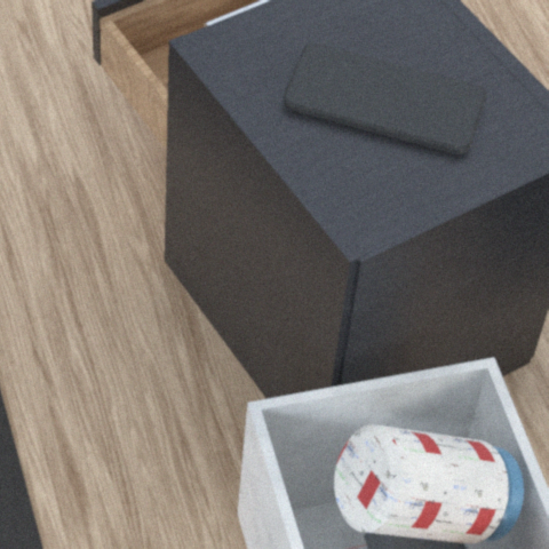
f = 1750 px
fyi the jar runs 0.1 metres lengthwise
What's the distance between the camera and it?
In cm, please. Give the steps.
Real size ≈ 10.0 cm, as given
Opposite edges: (336, 473), (521, 500)
Size in pixels = sqrt((521 - 336)^2 + (500 - 473)^2) = 187 px
Depth = focal length * real size / size in pixels = 1750 * 10.0 / 187 = 93.6 cm
